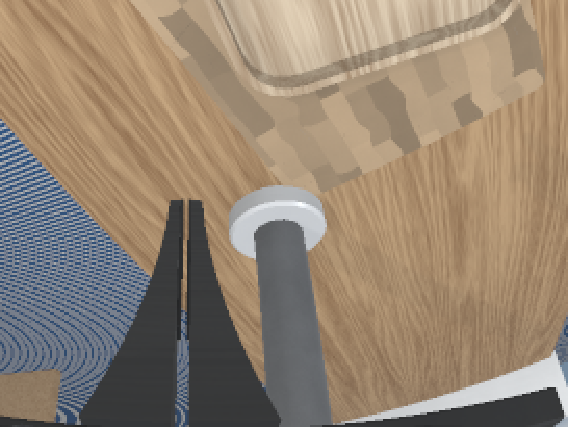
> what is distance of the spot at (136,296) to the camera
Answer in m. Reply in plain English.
Its depth is about 2.202 m.
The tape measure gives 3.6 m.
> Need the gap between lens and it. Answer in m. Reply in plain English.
Depth: 3.6 m.
